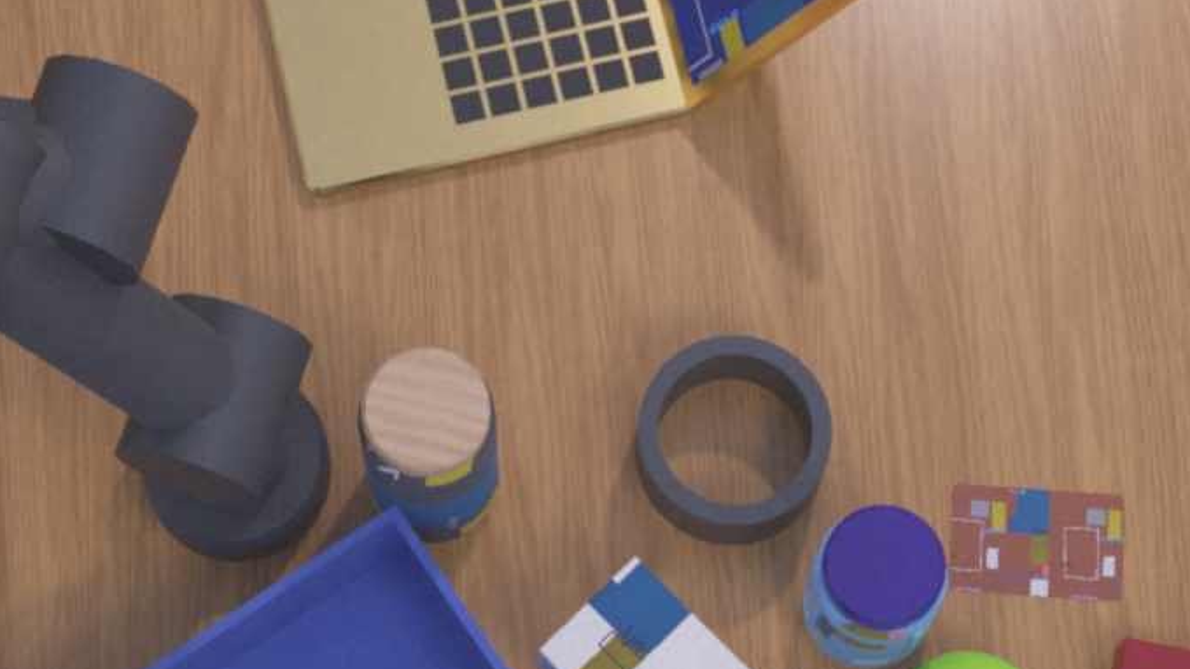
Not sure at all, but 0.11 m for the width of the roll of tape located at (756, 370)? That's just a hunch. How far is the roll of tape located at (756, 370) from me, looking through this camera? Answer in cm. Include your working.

Actual span ≈ 9.4 cm
Opposite edges: (637, 428), (828, 452)
Span in the image = √((828 − 637)² + (452 − 428)²) = 193 px
Focal length ≈ 3470 px
Depth = focal length × actual span ÷ span in the image = 3470 × 9.4 ÷ 193 = 169.0 cm
